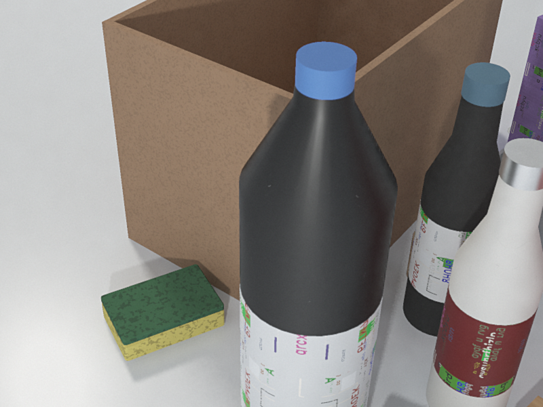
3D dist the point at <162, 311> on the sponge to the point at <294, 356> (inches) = 8
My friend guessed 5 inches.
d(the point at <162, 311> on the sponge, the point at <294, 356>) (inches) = 8
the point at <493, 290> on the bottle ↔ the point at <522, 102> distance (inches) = 14
